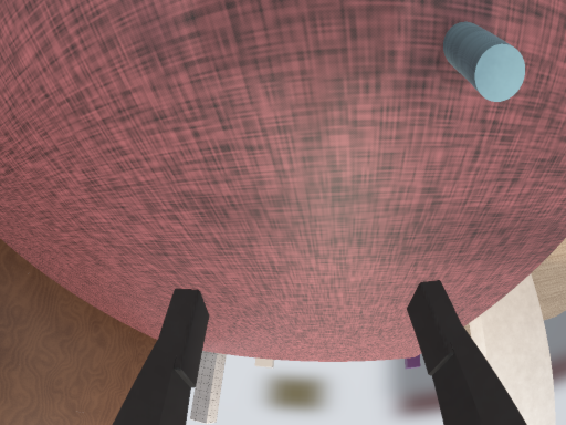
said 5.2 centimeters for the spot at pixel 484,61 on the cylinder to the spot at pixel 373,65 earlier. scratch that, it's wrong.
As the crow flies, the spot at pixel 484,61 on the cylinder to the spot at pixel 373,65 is 4.2 centimeters.
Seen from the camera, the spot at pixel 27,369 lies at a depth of 29.3 centimeters.
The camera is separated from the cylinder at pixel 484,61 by 5.4 centimeters.
